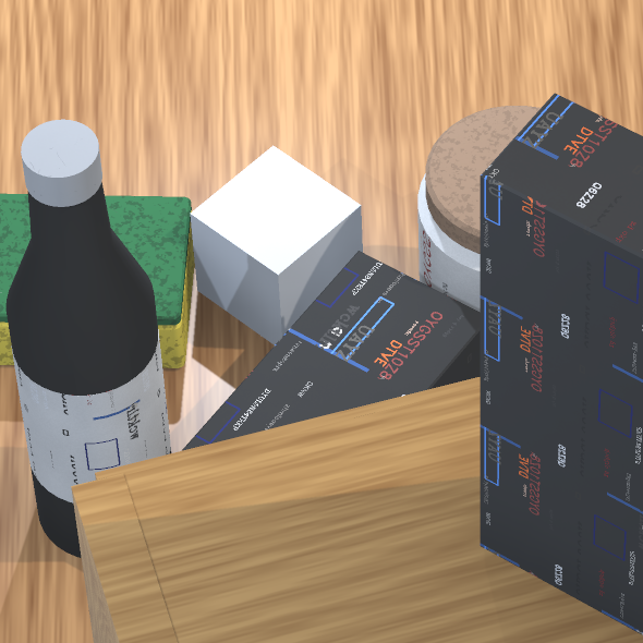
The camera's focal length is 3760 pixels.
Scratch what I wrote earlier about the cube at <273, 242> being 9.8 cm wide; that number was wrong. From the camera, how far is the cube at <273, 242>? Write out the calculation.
Physical span: about 7.7 cm
Endpoints: (212, 300), (325, 181)
Span in pixels = sqrt((325 - 212)^2 + (300 - 181)^2) = 164 px
Distance = focal length * physical span / span in pixels = 3760 * 7.7 / 164 = 176.5 cm
